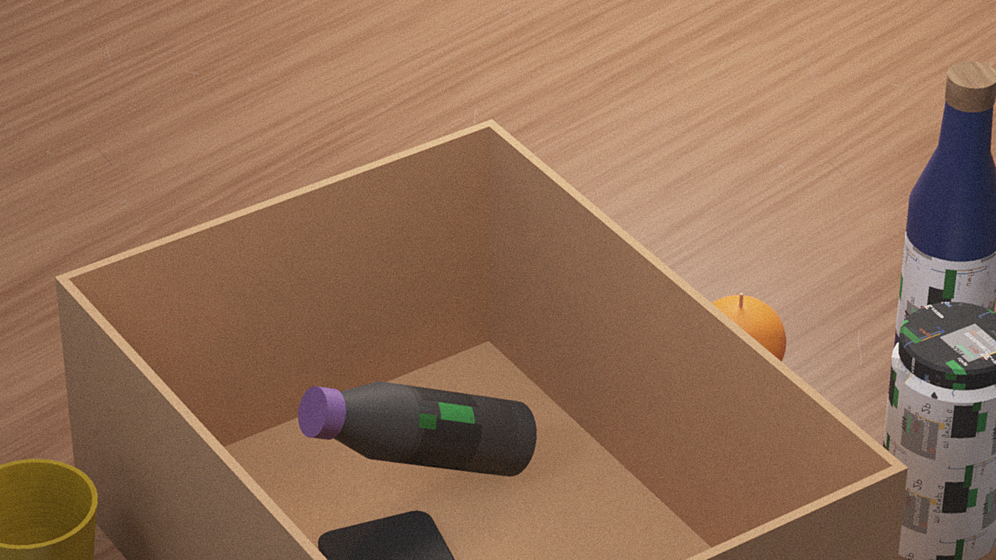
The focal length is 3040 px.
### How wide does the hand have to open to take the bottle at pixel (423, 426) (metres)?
About 0.05 m.

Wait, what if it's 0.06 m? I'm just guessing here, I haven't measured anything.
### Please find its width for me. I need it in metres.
About 0.05 m.

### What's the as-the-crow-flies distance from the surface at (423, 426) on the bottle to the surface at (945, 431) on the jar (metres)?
About 0.3 m.

